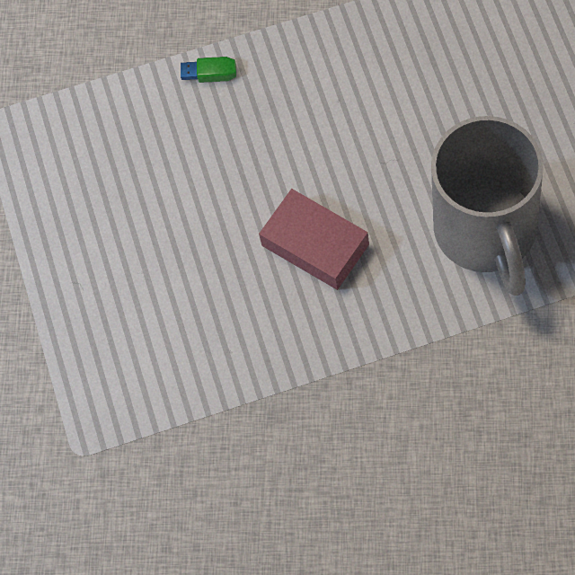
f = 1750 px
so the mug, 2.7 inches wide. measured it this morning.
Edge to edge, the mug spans 2.7 inches.
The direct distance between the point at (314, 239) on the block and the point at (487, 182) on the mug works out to 5 inches.
